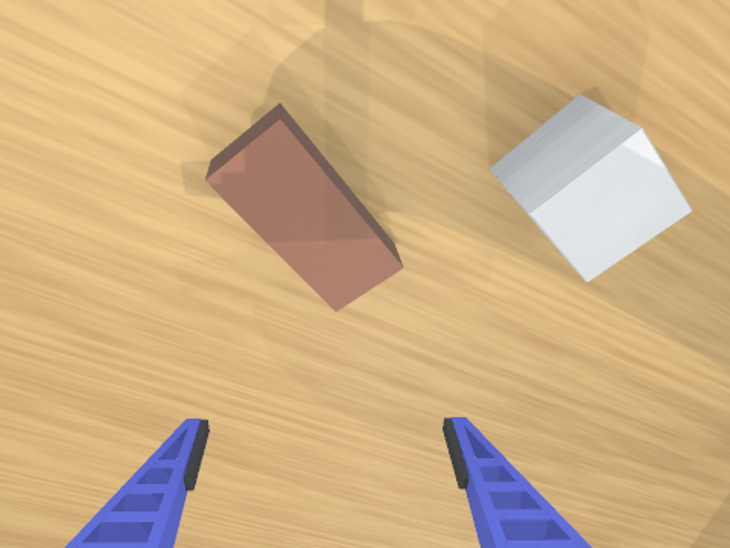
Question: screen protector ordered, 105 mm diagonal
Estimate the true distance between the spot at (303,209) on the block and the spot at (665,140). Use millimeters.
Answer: 182 mm

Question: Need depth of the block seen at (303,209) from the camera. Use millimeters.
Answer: 230 mm

